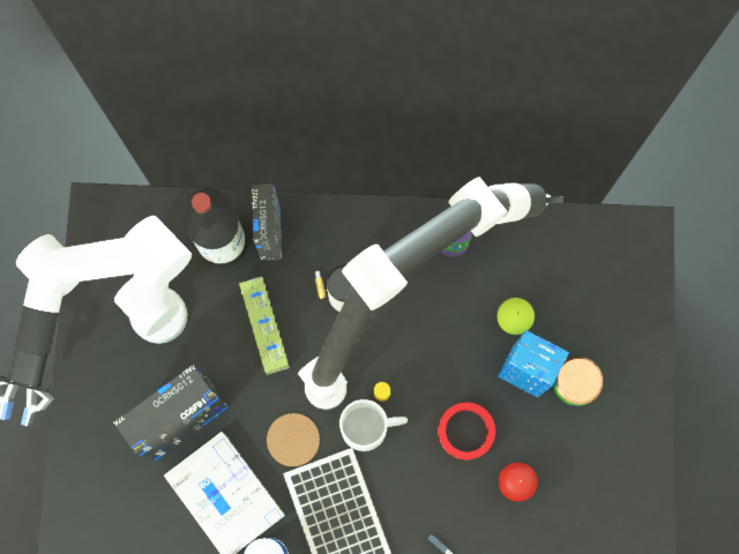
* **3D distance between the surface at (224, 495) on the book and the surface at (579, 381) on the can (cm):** 66
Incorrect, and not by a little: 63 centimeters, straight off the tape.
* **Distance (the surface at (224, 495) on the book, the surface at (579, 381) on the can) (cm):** 63
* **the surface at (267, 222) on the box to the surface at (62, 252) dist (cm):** 33
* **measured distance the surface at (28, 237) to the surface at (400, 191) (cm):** 92
